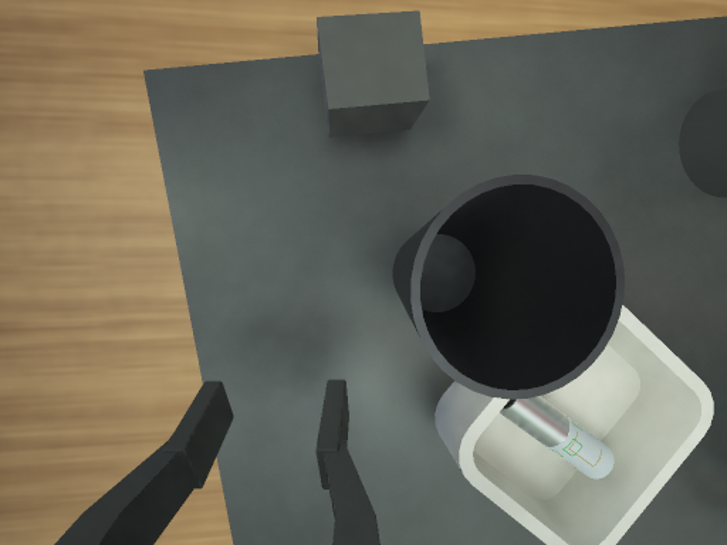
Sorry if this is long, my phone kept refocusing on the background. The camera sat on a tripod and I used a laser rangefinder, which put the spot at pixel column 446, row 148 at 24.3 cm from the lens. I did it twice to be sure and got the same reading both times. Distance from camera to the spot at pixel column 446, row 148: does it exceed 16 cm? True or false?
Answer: true
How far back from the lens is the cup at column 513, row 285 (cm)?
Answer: That's 20.4 cm.
